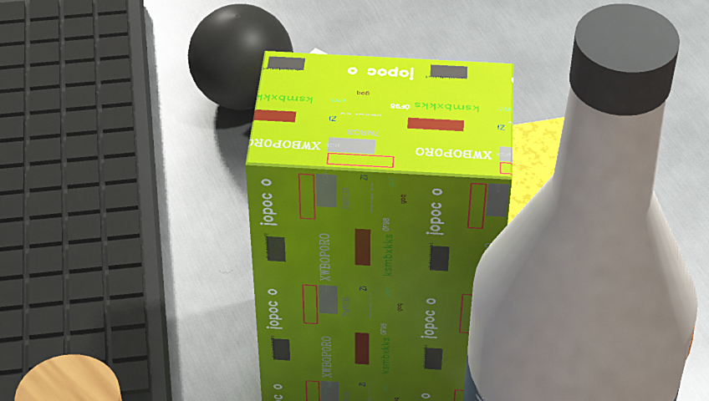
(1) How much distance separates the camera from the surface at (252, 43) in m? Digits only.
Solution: 0.837
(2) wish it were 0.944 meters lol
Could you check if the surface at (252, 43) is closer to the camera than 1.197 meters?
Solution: Yep
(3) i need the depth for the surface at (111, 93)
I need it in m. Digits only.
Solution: 0.861
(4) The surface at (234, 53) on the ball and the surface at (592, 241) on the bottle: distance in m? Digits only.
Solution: 0.372
